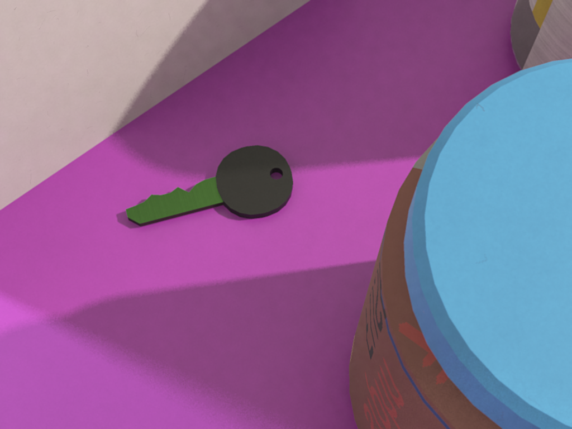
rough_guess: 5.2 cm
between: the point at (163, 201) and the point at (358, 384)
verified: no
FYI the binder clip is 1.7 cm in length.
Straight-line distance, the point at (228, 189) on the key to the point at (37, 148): 5.6 cm.
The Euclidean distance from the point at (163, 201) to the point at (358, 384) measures 8.5 cm.
